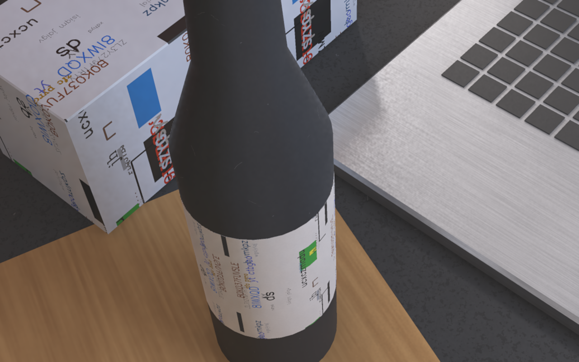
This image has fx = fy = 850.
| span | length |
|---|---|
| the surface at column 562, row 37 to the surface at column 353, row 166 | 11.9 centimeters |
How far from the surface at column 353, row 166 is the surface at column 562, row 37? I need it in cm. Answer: 11.9
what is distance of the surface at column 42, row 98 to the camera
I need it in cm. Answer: 28.9
